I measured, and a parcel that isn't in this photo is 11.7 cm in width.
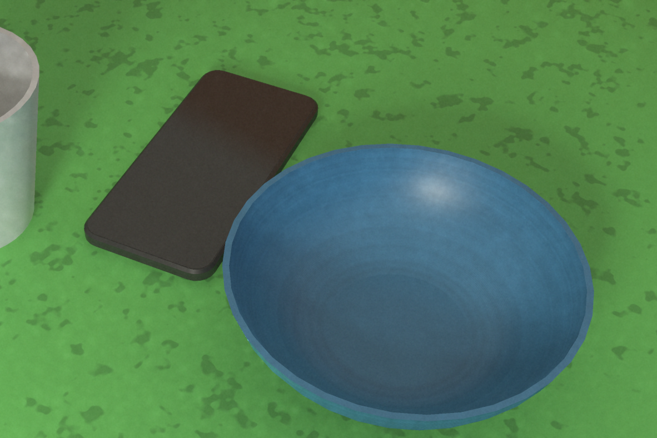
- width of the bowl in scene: 16 cm.
